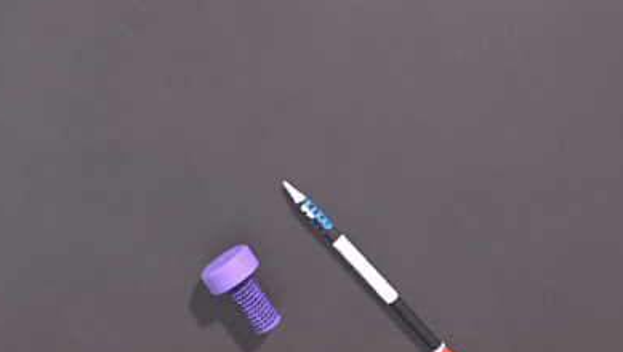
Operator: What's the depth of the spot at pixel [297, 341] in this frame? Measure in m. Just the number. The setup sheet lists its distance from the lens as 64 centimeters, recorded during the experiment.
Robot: 0.64
